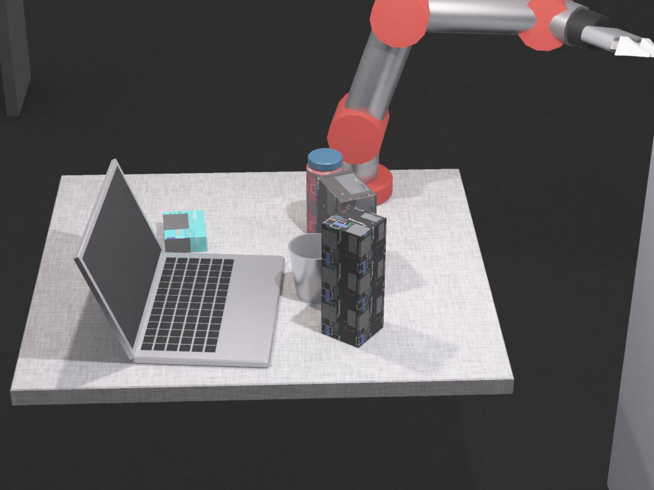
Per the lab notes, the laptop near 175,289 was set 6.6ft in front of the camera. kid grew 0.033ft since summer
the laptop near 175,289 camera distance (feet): 6.6
